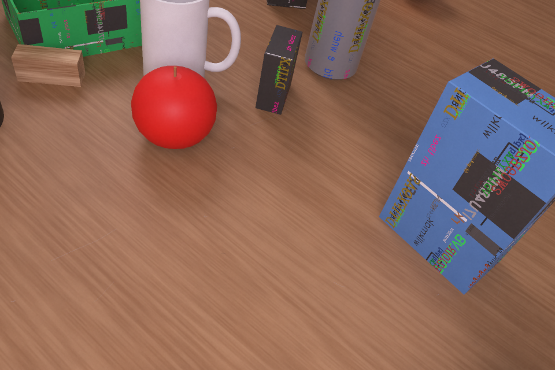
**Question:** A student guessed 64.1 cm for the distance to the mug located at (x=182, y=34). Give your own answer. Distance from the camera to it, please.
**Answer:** About 49.6 cm.

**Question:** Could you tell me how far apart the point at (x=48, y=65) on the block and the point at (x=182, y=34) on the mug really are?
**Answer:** About 14.9 cm.

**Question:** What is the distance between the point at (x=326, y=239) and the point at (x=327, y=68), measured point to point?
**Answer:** About 24.5 cm.

